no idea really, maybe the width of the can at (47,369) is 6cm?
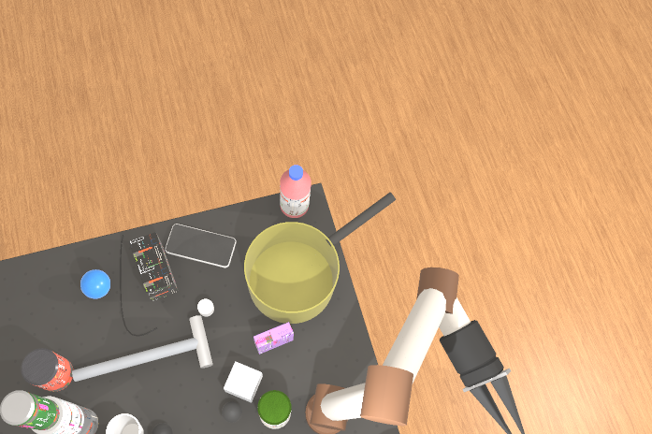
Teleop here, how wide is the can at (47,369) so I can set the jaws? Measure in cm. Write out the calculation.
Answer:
Depth ≈ 131.8 cm
Edge pixels: (39, 386), (55, 353)
Size in pixels = √((55 - 39)² + (386 - 353)²) = 37 px
Focal length ≈ 660 px
True size = depth × size in pixels / focal length = 131.8 × 37 / 660 = 7.4 cm
